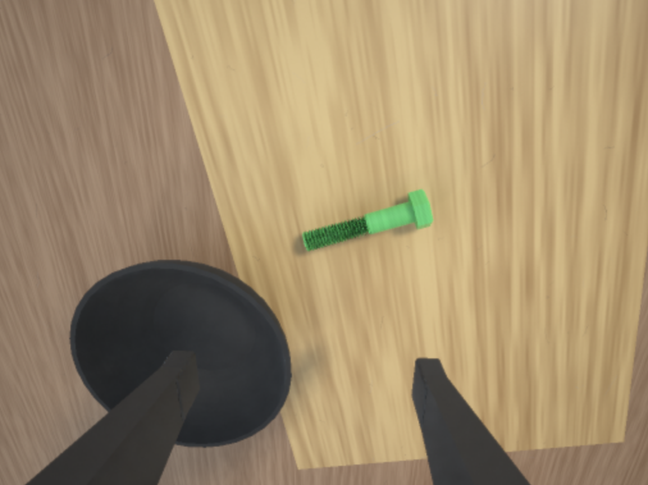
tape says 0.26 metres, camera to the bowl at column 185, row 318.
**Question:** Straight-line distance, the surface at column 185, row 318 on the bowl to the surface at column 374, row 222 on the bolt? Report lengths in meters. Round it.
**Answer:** approx. 0.16 metres

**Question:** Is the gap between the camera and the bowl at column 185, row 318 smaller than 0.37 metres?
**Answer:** yep

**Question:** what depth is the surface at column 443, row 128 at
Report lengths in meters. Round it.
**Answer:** approx. 0.21 metres

